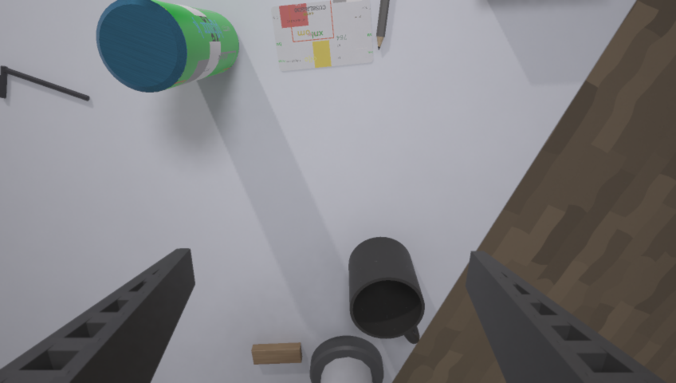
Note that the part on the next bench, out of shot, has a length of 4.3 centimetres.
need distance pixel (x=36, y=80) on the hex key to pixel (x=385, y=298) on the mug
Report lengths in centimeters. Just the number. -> 40.3
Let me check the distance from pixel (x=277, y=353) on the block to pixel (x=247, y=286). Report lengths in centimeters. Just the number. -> 9.3
